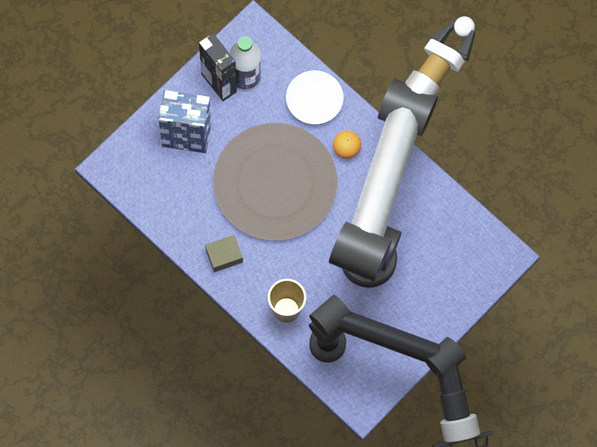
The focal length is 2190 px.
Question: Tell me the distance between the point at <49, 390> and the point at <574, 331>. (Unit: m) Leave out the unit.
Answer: 1.33

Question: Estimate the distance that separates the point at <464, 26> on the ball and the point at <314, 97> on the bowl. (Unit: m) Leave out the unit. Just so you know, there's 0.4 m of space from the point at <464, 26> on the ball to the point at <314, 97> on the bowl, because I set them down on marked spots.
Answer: 0.4

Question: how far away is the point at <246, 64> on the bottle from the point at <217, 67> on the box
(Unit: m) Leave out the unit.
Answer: 0.07

